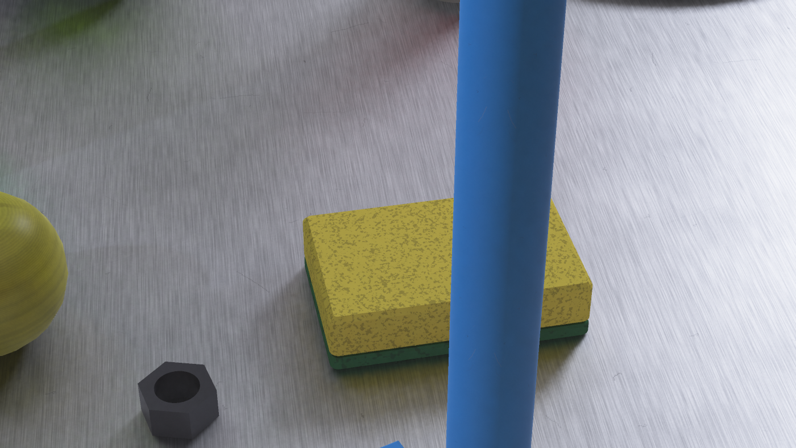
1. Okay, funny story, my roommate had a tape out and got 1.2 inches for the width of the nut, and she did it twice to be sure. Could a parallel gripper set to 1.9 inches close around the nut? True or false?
True
